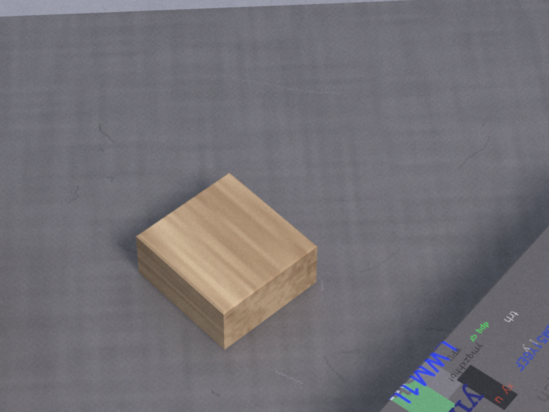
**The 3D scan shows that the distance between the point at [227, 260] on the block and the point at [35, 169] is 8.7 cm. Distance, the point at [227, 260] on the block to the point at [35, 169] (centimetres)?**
8.7 cm

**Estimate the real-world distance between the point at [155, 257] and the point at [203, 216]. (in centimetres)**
2.1 cm

